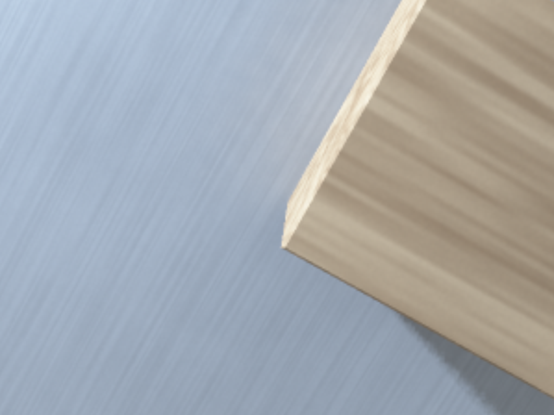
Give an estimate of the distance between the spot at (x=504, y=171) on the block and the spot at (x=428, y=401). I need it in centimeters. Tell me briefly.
Around 8.6 centimetres, point to point.
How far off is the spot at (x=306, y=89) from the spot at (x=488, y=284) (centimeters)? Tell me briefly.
Close to 7.4 centimetres.
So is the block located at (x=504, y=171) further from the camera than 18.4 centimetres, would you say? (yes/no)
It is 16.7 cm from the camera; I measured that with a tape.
No
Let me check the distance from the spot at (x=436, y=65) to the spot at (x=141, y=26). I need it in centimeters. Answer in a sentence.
It comes to 8.3 centimetres.
